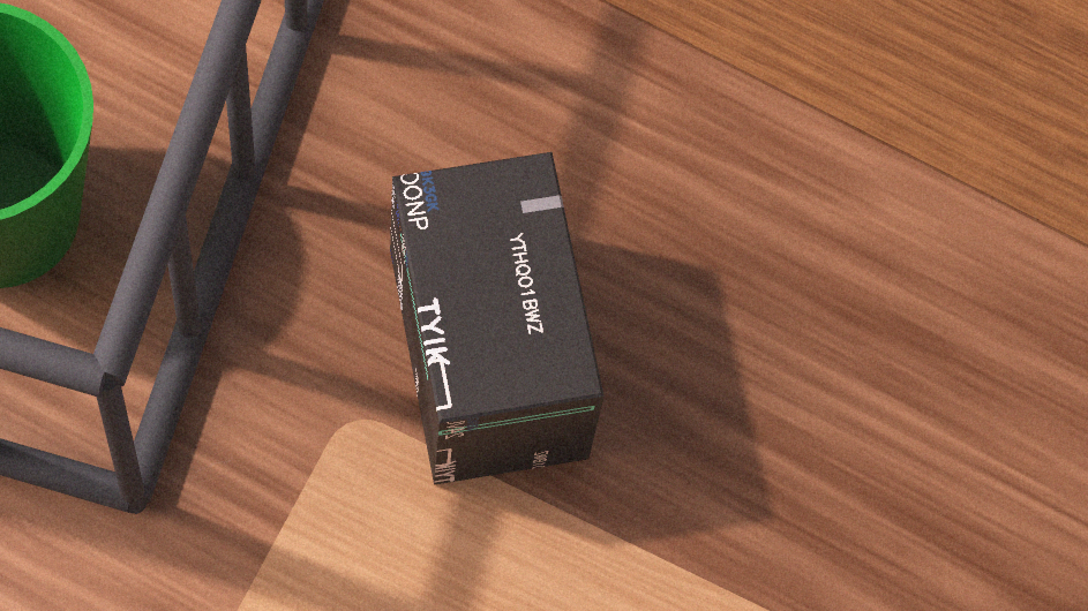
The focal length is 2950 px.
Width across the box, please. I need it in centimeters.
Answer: 5.5
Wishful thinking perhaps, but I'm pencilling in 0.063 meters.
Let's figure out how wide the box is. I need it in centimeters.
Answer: 5.5
